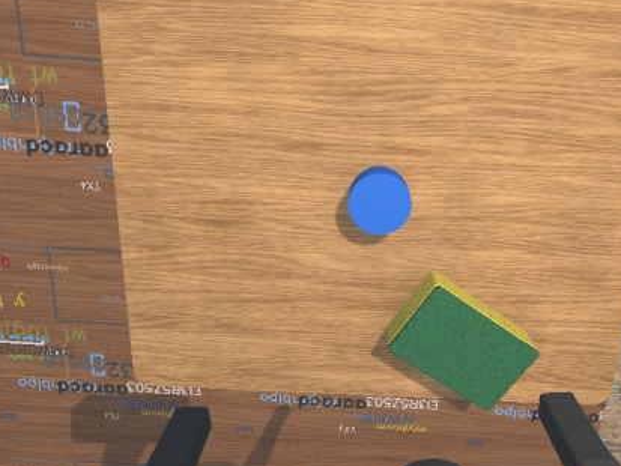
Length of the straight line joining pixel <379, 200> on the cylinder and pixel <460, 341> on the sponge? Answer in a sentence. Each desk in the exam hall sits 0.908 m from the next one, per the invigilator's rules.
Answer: They're about 0.136 m apart.
